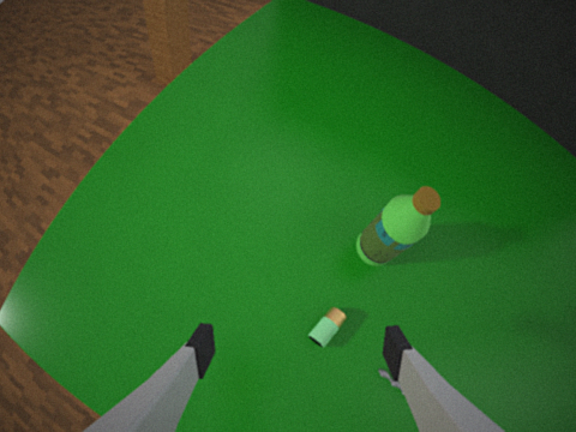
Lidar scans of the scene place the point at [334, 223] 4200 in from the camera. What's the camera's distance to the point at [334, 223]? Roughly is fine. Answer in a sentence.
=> 4200 in can't be right. It looks like about 19 in.
